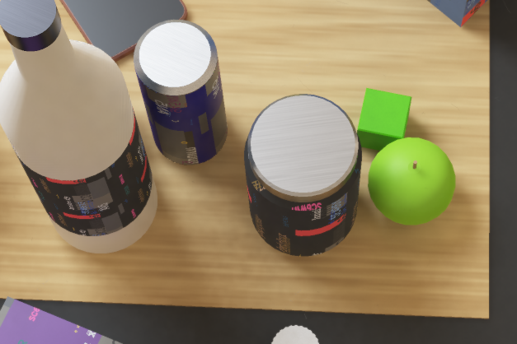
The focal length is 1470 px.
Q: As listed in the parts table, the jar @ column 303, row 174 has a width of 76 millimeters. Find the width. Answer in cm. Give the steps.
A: Physical size = 7.6 cm, as given
Answer: 7.6 cm
